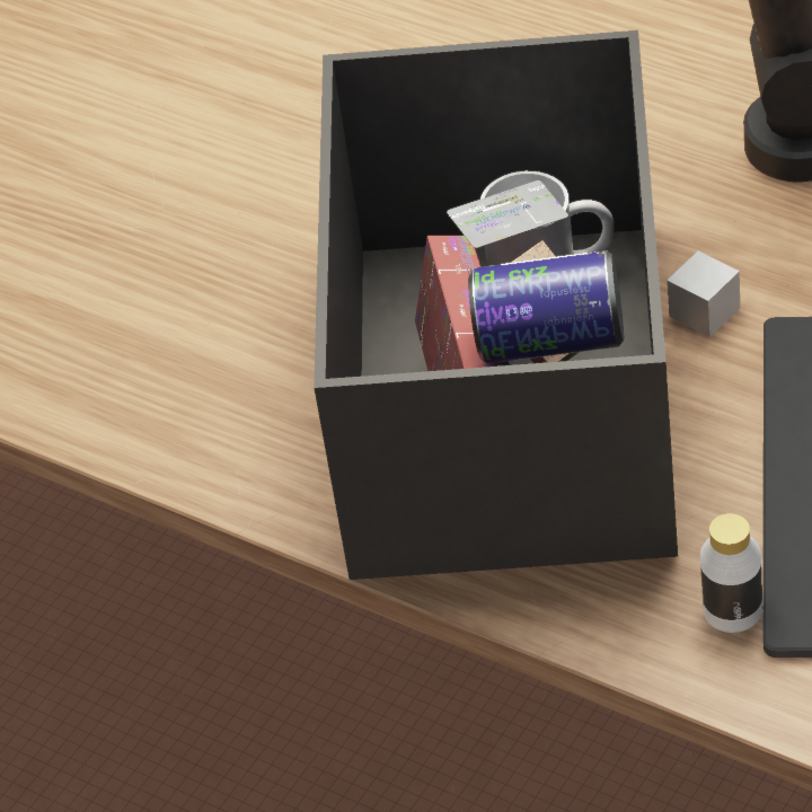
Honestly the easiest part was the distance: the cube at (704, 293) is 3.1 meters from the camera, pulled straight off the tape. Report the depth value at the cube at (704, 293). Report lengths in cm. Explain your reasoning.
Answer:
Depth ≈ 310.0 cm (your figure)
So the depth is 310.0 cm.
